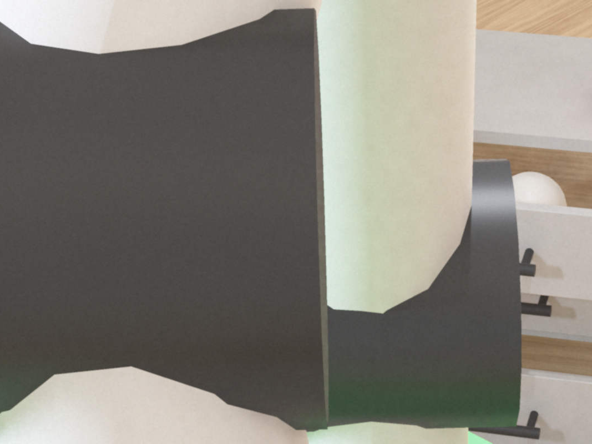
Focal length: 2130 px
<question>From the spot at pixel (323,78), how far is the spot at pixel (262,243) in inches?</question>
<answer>6.9 inches</answer>
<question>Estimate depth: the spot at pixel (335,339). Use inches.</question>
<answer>23.7 inches</answer>
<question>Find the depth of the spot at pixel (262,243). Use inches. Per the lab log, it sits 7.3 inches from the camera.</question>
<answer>7.3 inches</answer>
